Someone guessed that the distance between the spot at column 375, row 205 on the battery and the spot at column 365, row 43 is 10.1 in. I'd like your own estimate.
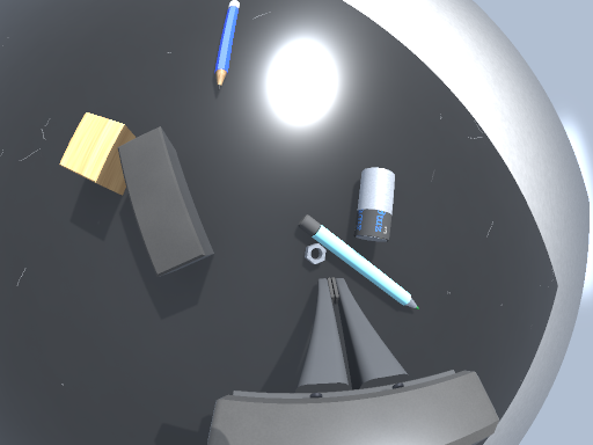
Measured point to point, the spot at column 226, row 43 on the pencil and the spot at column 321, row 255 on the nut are 7.6 in apart.
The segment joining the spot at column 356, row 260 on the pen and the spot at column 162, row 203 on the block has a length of 5.1 in.
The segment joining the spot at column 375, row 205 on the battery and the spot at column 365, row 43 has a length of 7.6 in.
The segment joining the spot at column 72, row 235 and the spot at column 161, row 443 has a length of 7.6 in.
